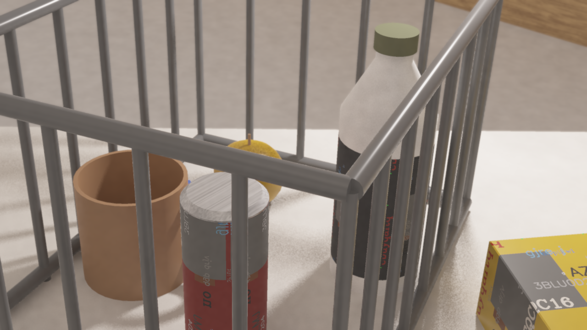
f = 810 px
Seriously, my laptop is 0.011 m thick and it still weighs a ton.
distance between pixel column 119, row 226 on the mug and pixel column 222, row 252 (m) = 0.125
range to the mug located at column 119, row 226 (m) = 0.562
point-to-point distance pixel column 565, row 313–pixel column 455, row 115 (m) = 0.158
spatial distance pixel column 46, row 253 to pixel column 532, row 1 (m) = 2.709
